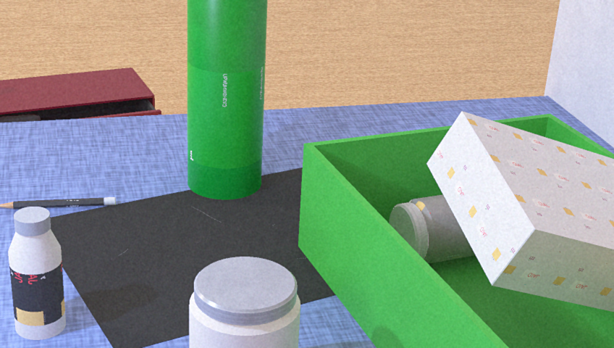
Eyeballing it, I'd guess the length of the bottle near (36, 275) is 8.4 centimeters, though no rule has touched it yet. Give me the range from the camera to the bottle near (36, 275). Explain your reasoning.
Actual size ≈ 12.1 cm
Opposite edges: (30, 206), (42, 338)
Size in the image = sqrt((42 - 30)^2 + (338 - 206)^2) = 133 px
Focal length ≈ 980 px
Depth = focal length * actual size / size in the image = 980 * 12.1 / 133 = 89.2 cm
